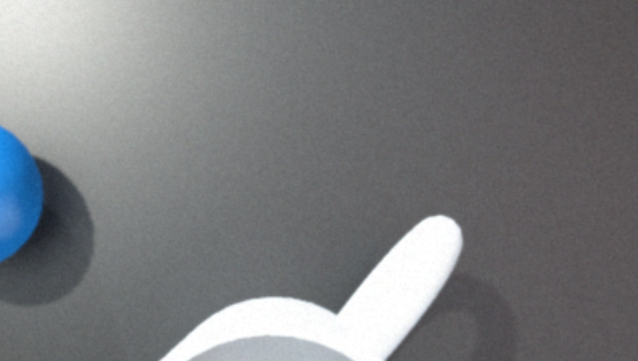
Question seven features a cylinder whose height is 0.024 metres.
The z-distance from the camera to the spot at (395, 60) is 0.254 metres.
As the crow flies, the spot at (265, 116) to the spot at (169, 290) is 0.06 metres.
